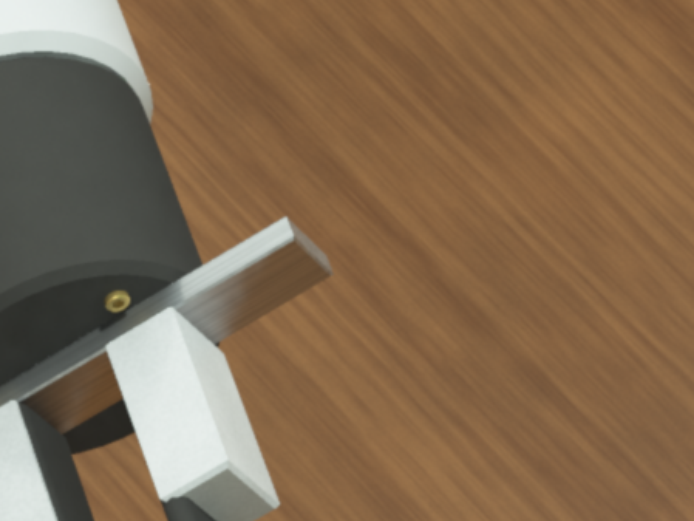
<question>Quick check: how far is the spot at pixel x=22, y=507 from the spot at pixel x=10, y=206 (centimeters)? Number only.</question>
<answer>6</answer>
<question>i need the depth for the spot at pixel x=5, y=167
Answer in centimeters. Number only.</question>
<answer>99</answer>
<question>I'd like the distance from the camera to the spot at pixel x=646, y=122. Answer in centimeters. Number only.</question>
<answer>128</answer>
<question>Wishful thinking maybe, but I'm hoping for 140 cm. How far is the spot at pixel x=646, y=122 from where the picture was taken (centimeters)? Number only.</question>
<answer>128</answer>
